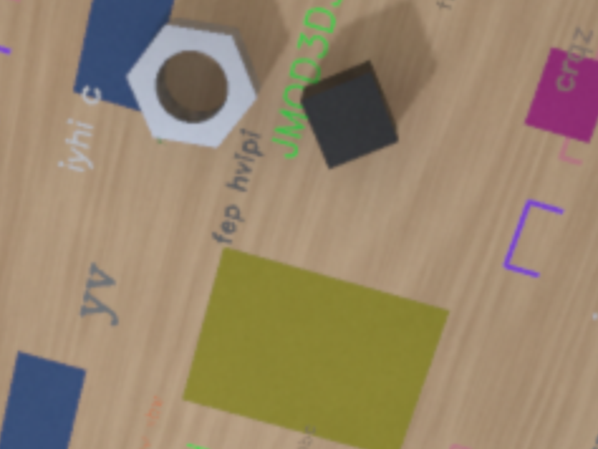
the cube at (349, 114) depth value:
15.1 inches
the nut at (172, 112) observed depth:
15.6 inches
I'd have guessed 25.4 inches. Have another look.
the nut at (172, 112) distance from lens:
15.6 inches
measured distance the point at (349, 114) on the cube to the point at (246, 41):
1.9 inches
